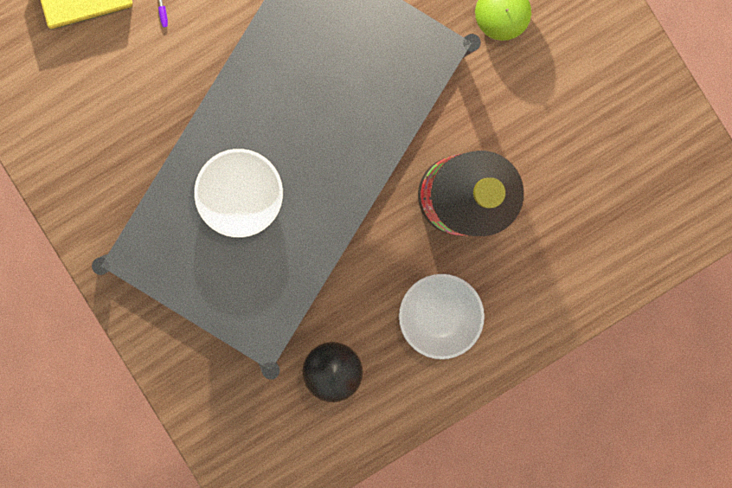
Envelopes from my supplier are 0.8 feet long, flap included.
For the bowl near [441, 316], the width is 0.3 feet.
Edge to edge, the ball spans 0.2 feet.
